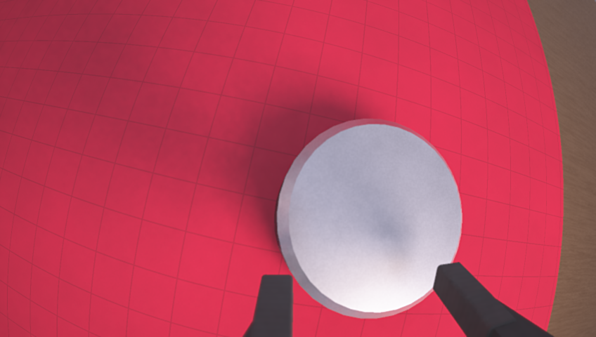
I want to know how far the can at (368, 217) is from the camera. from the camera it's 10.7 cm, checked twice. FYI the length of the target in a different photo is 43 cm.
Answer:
10.7 cm
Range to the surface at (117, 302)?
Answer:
11.7 cm
